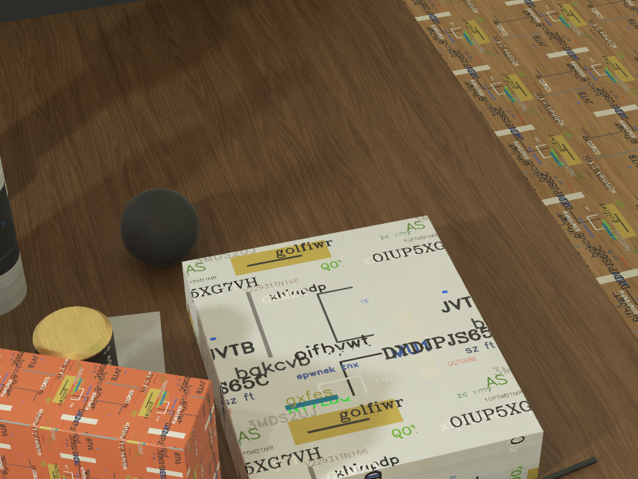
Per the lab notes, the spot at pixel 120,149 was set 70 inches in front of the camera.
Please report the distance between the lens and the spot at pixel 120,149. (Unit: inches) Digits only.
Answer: 70
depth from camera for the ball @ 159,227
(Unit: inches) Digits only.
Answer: 60.6
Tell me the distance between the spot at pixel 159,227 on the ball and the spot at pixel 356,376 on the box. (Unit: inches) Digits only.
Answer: 12.5
